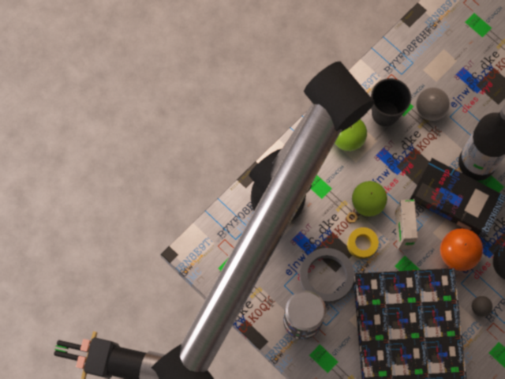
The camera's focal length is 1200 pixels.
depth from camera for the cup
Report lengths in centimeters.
243
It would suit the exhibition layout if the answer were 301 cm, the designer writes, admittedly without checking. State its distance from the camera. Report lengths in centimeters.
243
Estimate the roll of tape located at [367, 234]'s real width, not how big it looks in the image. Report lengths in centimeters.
6
